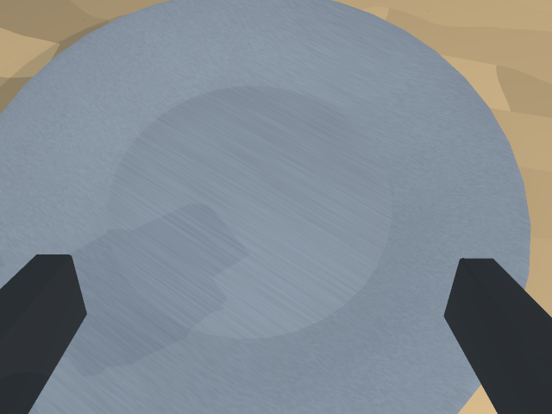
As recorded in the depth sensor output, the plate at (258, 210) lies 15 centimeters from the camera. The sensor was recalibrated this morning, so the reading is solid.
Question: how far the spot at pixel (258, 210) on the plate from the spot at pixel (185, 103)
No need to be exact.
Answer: 6 centimeters

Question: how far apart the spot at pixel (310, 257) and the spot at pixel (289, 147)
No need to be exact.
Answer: 5 centimeters

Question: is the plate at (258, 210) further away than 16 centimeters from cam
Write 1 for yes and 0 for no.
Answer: 0

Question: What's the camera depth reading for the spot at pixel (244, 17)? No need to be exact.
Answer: 18 centimeters

